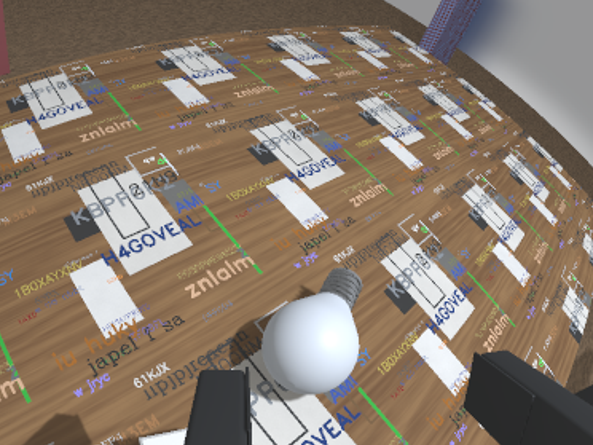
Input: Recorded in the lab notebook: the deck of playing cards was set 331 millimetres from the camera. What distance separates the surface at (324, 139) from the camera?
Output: 434 millimetres
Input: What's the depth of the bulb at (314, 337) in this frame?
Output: 210 millimetres
